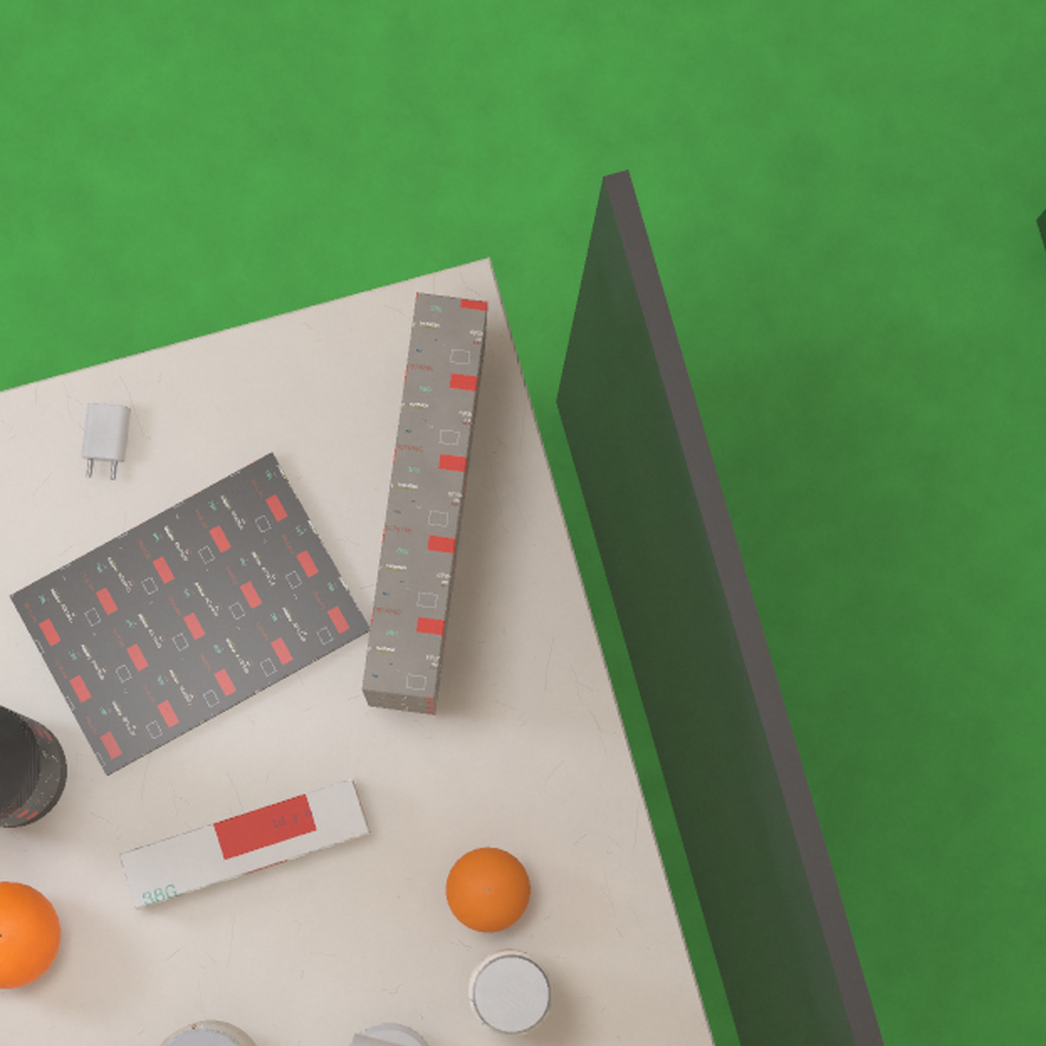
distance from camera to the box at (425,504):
225 cm.
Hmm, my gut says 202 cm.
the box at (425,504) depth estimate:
225 cm.
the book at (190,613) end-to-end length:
24 cm.
